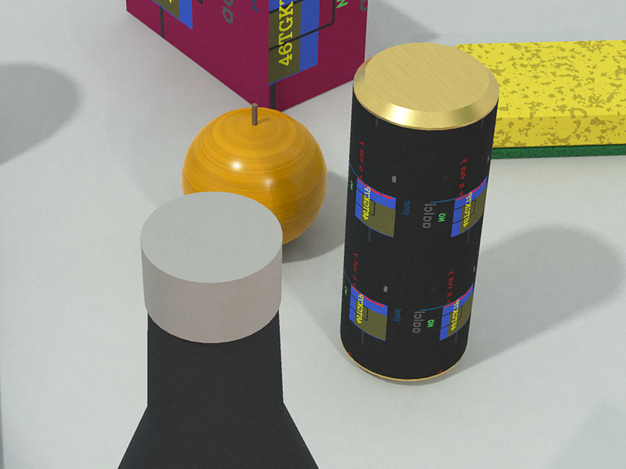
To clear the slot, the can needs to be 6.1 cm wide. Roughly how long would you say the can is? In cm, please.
about 13.8 cm
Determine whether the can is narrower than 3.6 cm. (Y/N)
N
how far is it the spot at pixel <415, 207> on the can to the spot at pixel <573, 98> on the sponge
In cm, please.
about 20.3 cm
